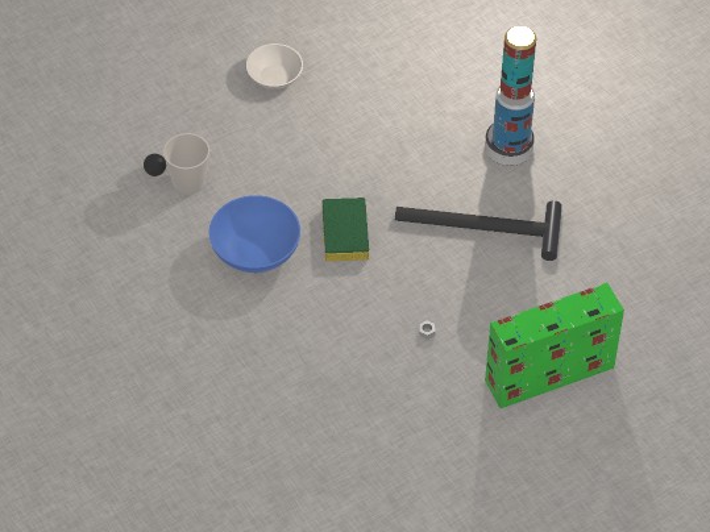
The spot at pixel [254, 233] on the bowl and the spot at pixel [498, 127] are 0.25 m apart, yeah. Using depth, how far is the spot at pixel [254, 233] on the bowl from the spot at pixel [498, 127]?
0.25 m
